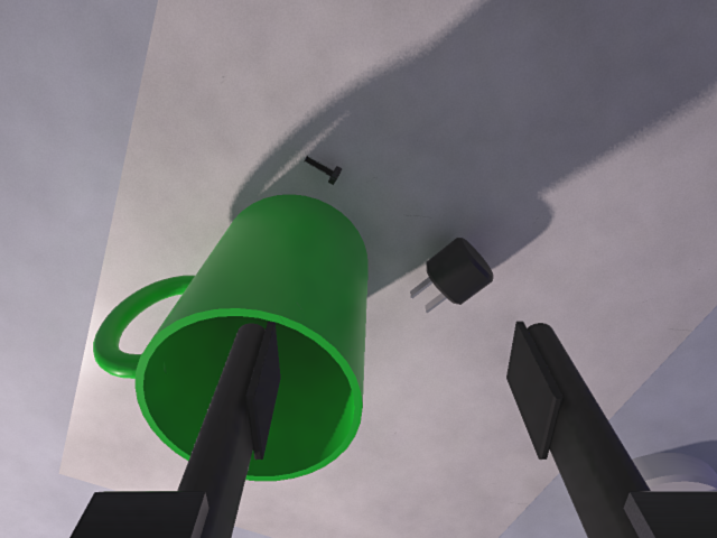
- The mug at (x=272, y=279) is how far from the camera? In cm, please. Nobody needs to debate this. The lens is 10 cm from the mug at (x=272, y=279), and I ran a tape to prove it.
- 10 cm.
